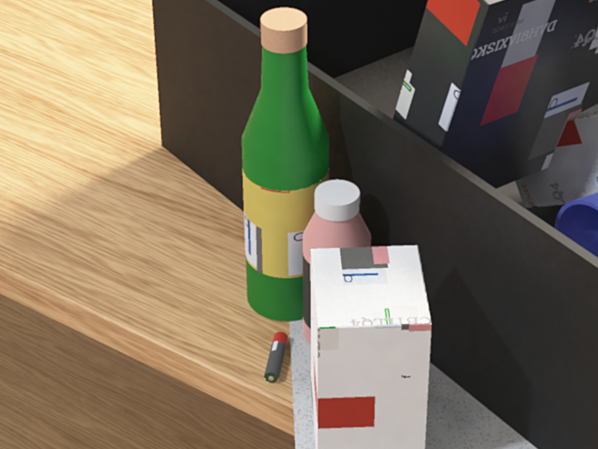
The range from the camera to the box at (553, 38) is 112.6 centimetres.
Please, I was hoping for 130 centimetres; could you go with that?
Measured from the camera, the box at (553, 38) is 112.6 centimetres away.
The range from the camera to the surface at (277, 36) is 107.8 centimetres.
